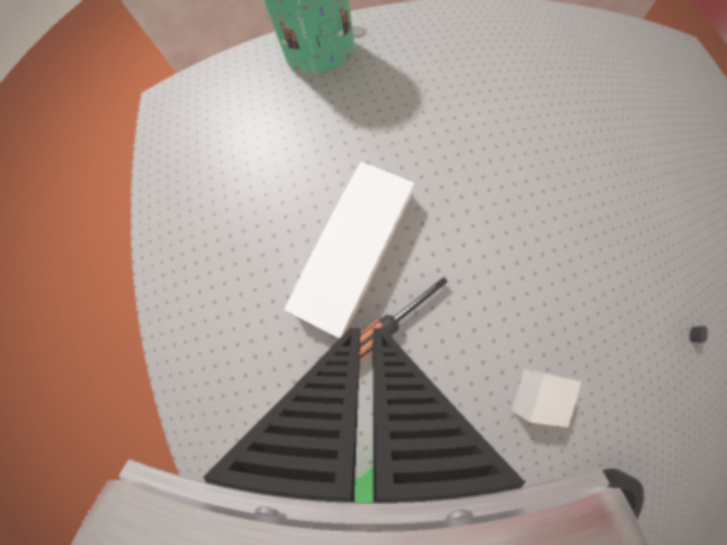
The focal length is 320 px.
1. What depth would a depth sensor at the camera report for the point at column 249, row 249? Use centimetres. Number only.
24.3
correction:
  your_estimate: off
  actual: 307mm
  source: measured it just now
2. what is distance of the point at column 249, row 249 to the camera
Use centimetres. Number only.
30.7
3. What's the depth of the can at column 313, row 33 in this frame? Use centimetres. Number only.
27.1
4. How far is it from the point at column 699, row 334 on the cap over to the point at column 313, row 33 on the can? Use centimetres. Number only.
59
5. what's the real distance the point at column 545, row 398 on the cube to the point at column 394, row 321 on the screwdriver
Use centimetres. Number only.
15.1
